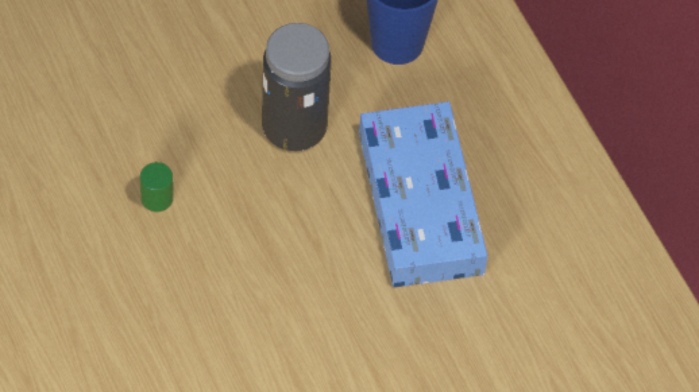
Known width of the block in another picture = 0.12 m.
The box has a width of 0.09 m.
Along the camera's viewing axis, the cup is 2.7 m out.
